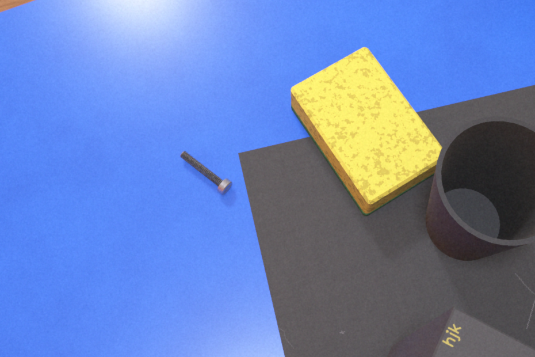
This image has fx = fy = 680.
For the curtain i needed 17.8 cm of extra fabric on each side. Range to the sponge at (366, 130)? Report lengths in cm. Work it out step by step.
Actual size ≈ 10.3 cm
Endpoints: (326, 68), (408, 190)
Apparent size = √((408 − 326)² + (190 − 68)²) = 147 px
Distance from the camera = focal length × actual size ÷ apparent size = 680 × 10.3 ÷ 147 = 47.6 cm
